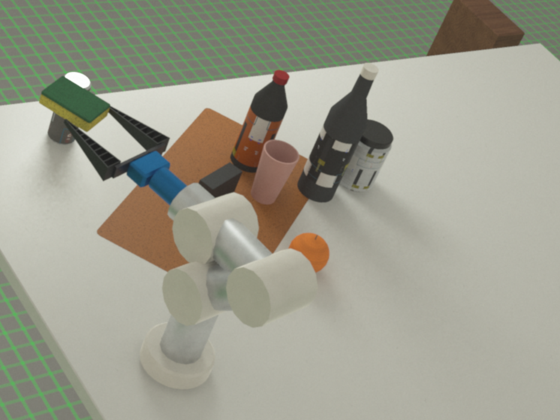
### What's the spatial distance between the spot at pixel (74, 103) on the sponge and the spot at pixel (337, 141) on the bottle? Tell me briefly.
1.9 feet or so.

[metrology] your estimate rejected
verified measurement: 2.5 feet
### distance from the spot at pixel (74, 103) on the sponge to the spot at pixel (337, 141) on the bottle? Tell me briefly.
Straight line: 2.5 feet.

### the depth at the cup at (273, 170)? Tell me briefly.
10.3 feet from the camera.

